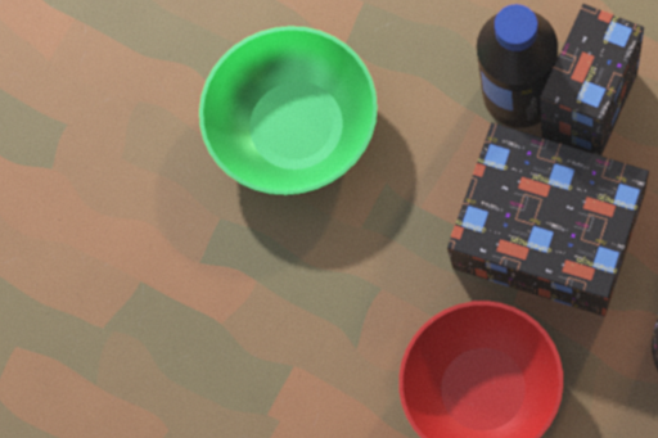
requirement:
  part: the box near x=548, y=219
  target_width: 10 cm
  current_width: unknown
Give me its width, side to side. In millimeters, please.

124 mm

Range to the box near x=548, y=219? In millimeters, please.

Estimated at 1048 mm.

